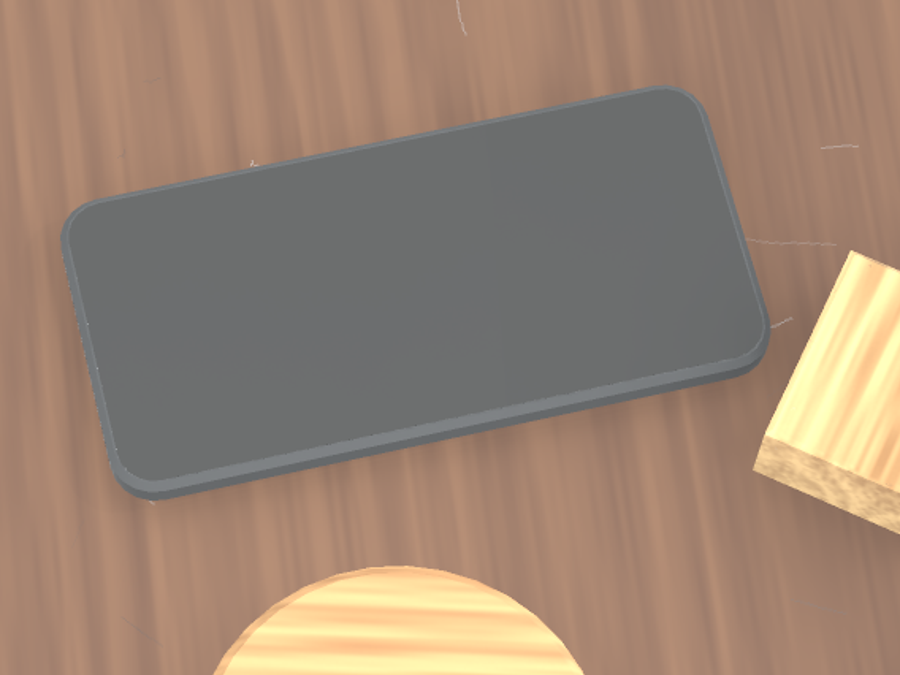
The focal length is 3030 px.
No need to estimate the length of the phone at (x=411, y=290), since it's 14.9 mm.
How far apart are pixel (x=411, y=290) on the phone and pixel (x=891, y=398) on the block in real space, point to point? About 10.8 centimeters
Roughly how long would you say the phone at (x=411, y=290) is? Roughly 14.9 centimeters. The 14.9 mm figure must have the wrong number or unit.
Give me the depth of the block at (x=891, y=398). About 65 centimeters
